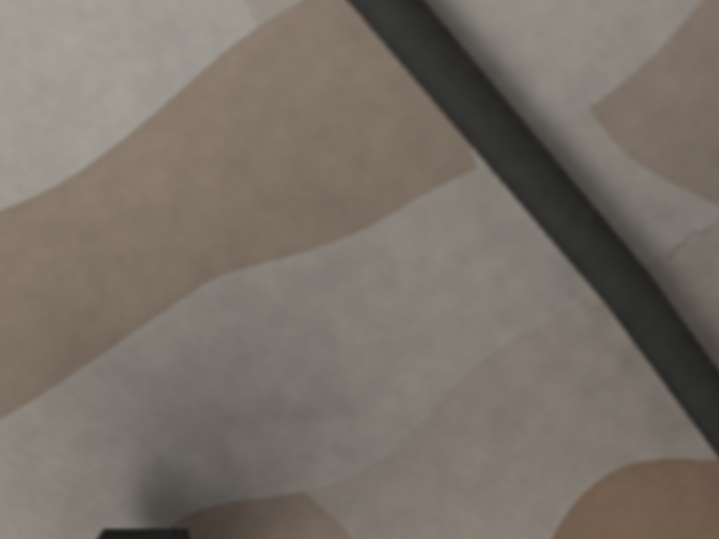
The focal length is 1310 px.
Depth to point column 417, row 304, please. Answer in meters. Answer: 0.098 meters.
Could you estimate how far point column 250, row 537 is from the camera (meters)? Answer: 0.112 meters.
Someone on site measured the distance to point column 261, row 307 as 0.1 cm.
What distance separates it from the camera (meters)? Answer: I think there's been a mix-up: it looks like 0.101 meters, not 0.1 cm.
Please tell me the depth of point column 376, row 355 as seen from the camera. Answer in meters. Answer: 0.101 meters.
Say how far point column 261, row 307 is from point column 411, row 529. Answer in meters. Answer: 0.023 meters.
